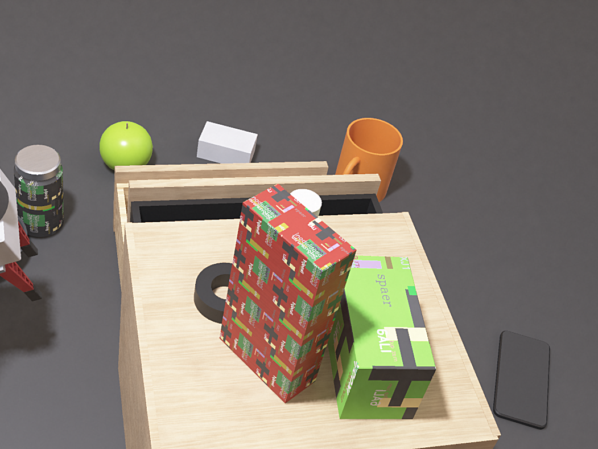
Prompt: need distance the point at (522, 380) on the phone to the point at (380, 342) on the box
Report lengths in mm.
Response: Roughly 487 mm in a straight line.

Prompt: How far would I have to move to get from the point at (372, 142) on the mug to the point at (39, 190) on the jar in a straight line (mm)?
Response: approx 520 mm

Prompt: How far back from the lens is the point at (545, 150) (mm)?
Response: 1564 mm, roughly.

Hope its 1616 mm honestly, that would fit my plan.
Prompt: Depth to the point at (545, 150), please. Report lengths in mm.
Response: 1564 mm.

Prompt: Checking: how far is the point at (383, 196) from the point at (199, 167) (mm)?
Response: Roughly 331 mm in a straight line.

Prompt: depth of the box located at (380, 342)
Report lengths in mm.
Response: Close to 769 mm.

